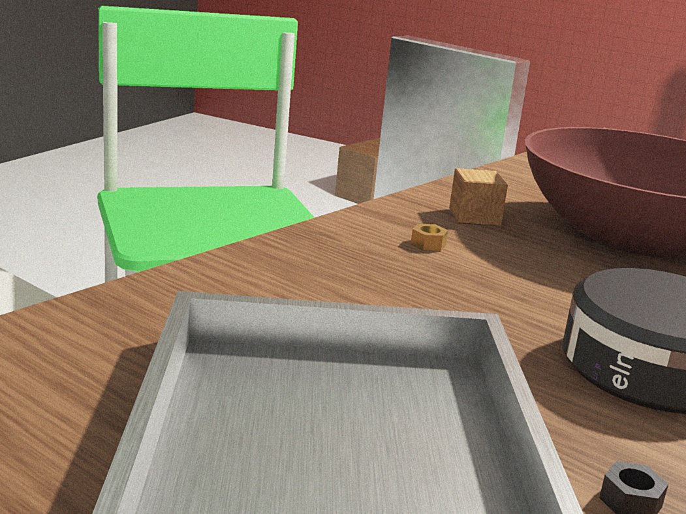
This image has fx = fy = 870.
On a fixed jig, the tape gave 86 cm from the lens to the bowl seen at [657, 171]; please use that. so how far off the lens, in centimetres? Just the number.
86
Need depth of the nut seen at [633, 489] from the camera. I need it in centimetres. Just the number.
40
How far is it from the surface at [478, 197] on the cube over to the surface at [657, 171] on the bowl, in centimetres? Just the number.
21.9
